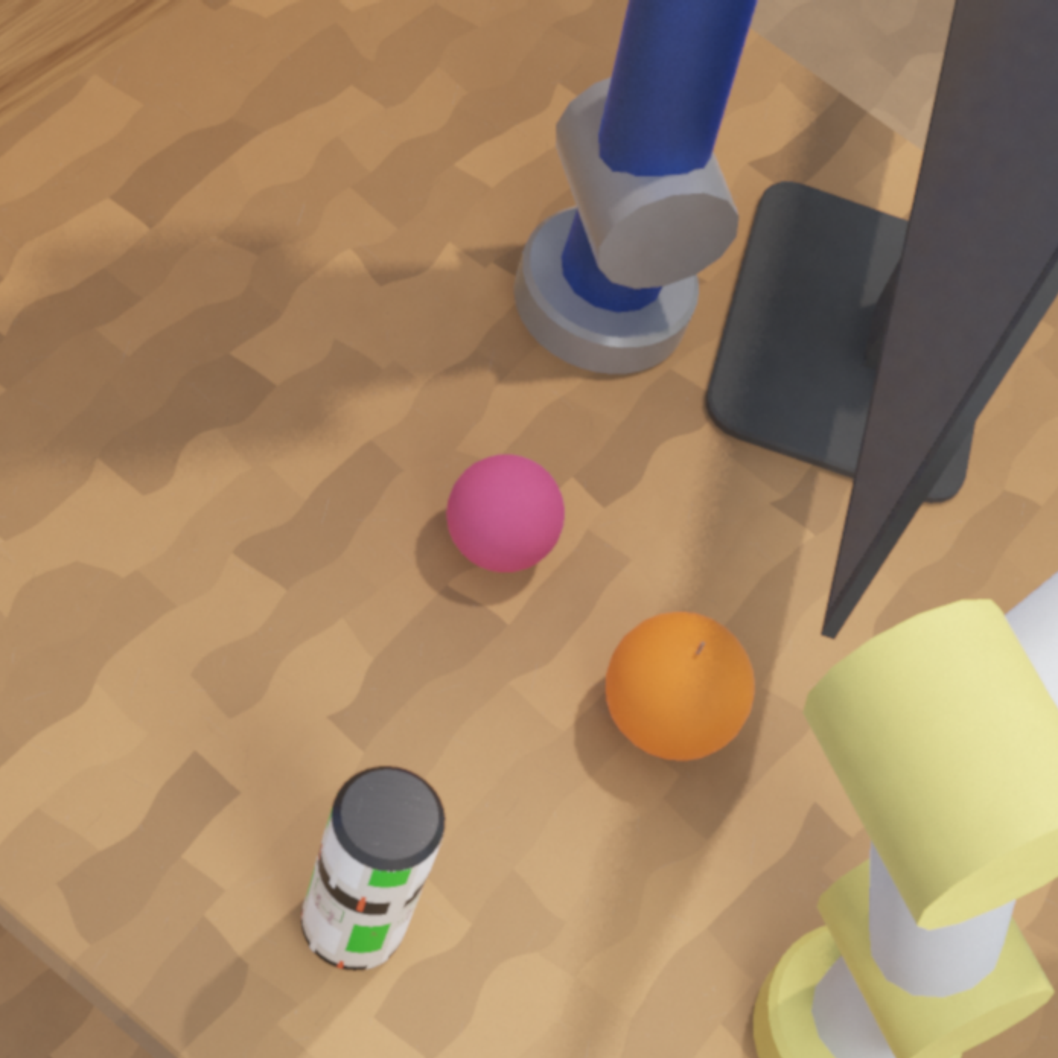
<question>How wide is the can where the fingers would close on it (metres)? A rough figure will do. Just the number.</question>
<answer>0.05</answer>
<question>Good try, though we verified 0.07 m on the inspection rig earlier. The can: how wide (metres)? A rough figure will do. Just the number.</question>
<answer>0.07</answer>
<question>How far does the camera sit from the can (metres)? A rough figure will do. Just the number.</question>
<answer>1.32</answer>
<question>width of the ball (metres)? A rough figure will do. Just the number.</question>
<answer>0.09</answer>
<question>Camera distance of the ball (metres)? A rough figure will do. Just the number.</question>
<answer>1.6</answer>
